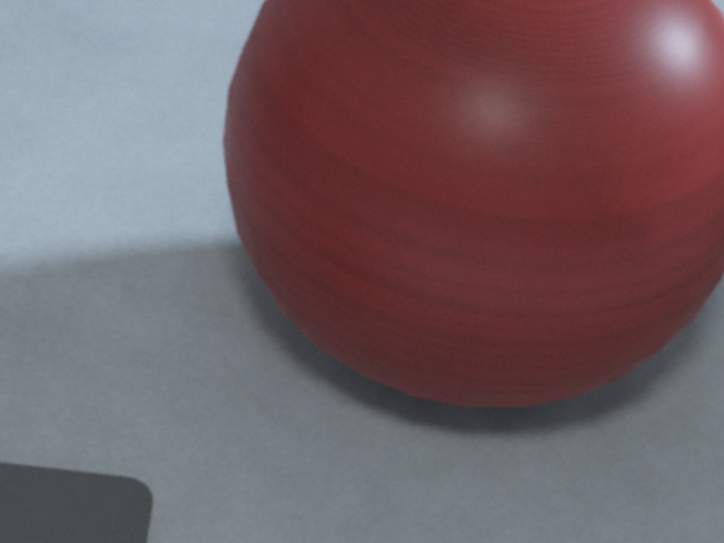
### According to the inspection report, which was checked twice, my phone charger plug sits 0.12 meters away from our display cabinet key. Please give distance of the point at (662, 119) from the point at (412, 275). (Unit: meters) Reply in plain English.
0.03 meters or so.

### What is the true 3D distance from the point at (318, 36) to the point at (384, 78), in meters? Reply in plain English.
It comes to 0.01 meters.

